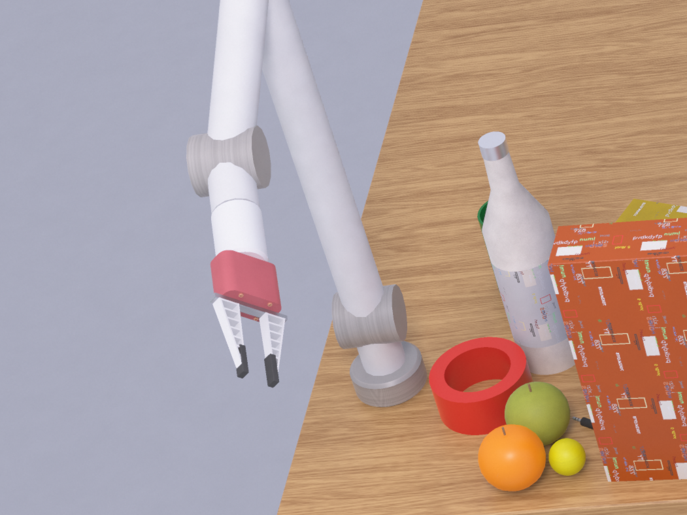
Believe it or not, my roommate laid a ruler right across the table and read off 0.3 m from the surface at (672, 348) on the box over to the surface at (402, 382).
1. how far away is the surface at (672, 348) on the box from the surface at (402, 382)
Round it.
0.3 m.
